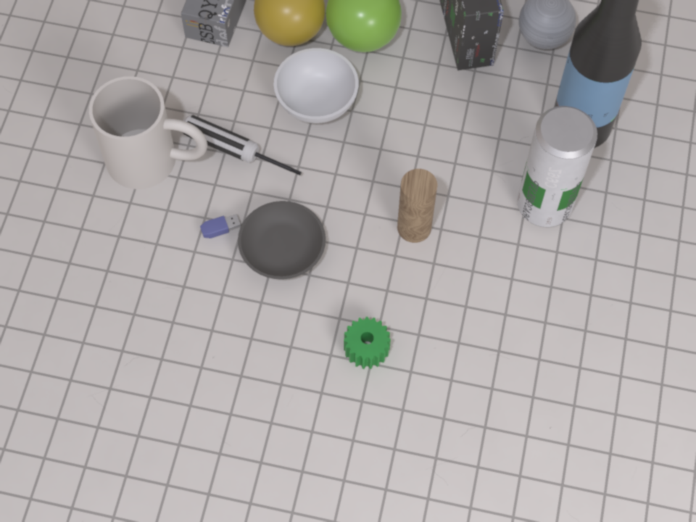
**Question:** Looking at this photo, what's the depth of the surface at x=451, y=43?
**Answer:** 1281 mm.

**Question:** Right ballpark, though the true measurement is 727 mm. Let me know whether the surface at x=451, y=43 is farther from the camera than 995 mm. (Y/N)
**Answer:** N.

